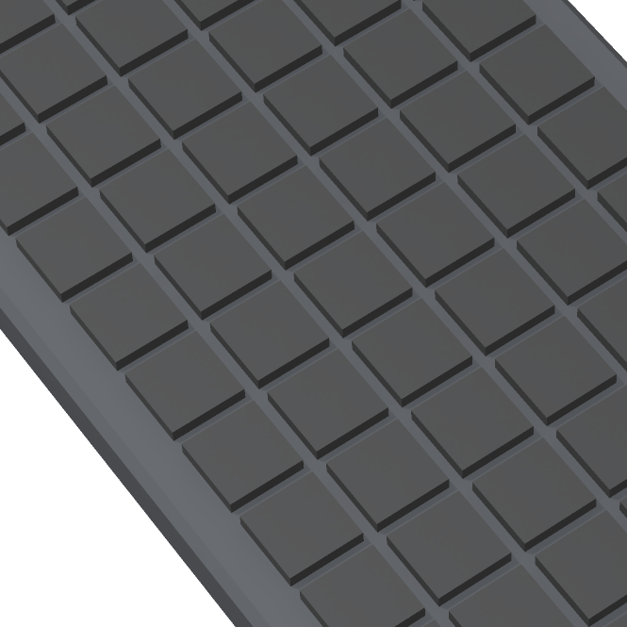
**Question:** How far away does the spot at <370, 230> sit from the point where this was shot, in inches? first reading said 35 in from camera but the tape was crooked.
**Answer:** Somewhere near 29.2 in.

